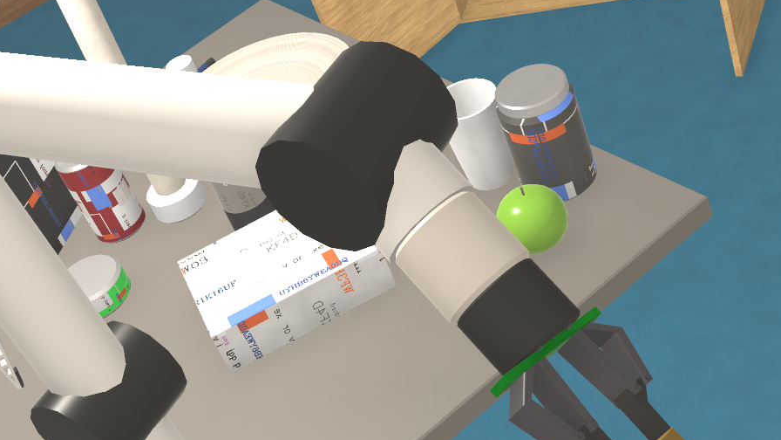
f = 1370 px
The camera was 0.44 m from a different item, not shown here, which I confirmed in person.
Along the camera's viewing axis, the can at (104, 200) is 1.6 m out.
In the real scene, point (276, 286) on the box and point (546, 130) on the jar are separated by 0.3 m, point to point.
